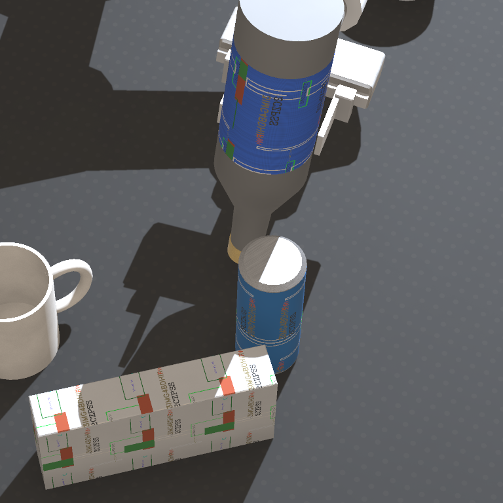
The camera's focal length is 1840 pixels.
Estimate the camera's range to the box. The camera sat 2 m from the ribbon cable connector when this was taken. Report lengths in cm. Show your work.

Physical size ≈ 18.9 cm
Opposite edges: (35, 443), (276, 389)
Size in the image = sqrt((276 - 35)^2 + (443 - 389)^2) = 247 px
Distance = focal length * physical size / size in the image = 1840 * 18.9 / 247 = 140.8 cm
